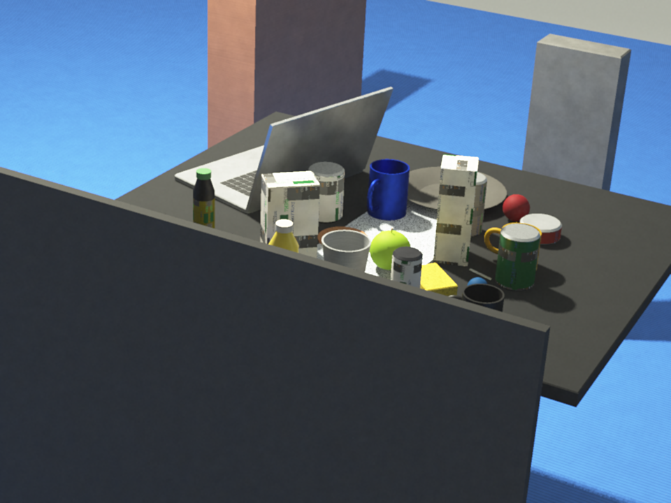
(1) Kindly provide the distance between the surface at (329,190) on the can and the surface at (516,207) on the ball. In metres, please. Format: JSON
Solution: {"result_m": 0.39}
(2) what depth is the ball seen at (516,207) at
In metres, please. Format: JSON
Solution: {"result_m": 2.63}
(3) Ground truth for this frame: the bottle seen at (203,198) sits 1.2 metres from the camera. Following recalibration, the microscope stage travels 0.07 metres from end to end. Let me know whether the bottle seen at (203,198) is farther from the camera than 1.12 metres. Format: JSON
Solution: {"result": true}
